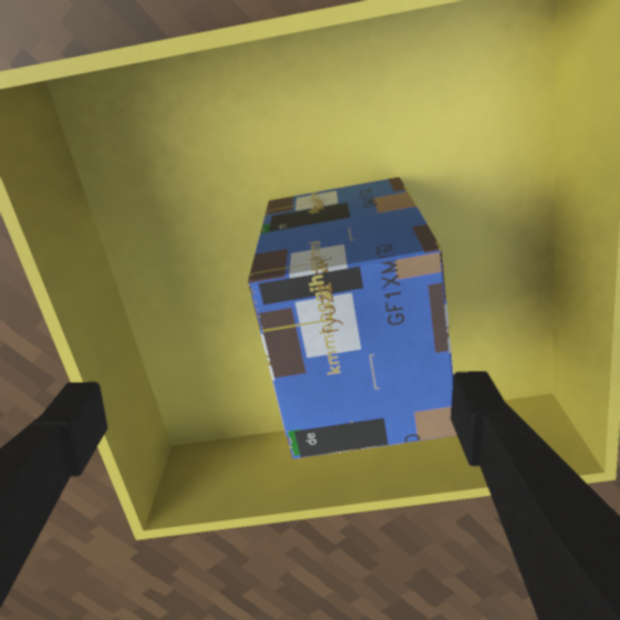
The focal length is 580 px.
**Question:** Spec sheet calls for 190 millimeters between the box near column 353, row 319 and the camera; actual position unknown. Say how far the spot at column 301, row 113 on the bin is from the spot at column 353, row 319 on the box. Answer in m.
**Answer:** Around 0.097 m.

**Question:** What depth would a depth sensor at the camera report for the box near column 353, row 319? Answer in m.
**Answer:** Around 0.163 m.

